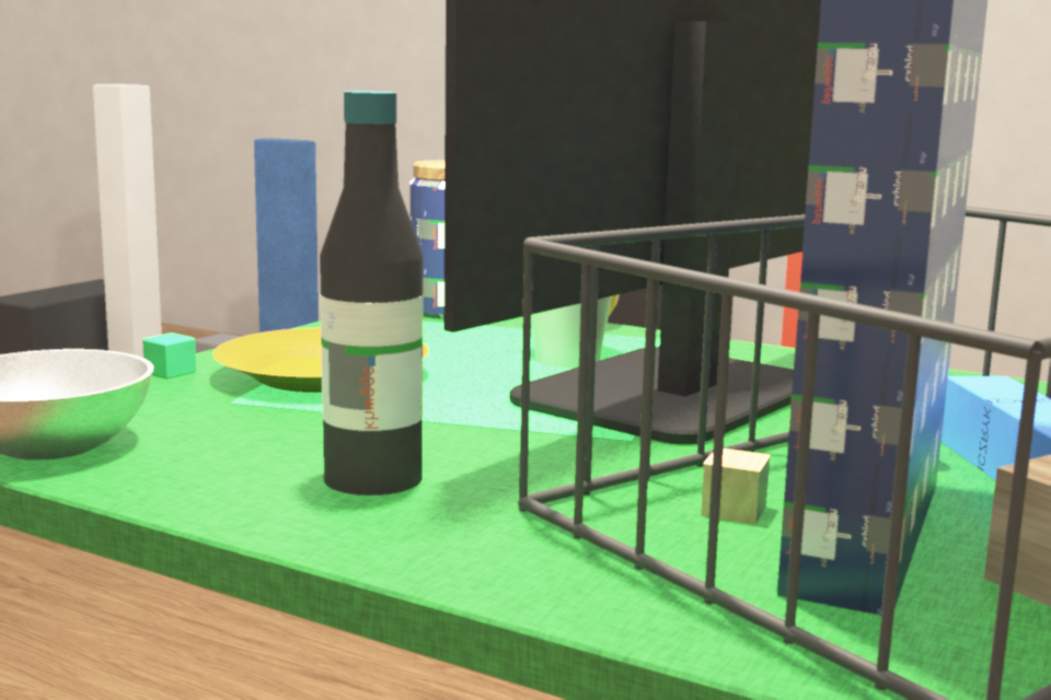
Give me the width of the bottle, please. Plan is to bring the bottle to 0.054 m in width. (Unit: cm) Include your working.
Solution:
Distance from the camera ~ 68.9 cm
Edges: (321, 293), (423, 293)
Size in pixels = 423 - 321 = 102 px
Focal length ~ 1200 px
True size = distance from the camera * size in pixels / focal length = 68.9 * 102 / 1200 = 5.9 cm
